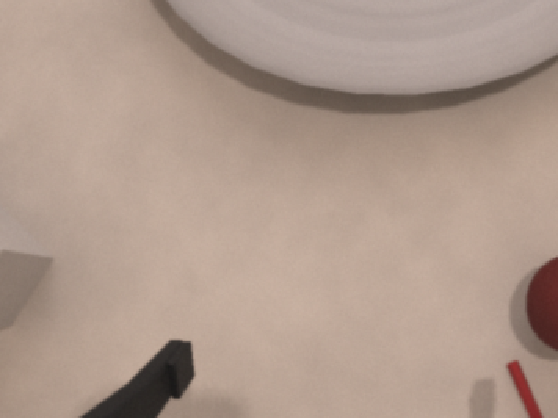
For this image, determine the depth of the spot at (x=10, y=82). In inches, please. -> approximately 12.3 inches
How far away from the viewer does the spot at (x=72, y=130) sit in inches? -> approximately 11.8 inches
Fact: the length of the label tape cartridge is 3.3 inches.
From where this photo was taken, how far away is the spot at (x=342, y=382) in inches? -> approximately 10.2 inches
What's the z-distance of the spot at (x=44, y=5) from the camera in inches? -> approximately 12.4 inches
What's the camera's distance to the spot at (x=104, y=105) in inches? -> approximately 11.7 inches
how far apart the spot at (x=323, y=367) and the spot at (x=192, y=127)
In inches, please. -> approximately 4.7 inches
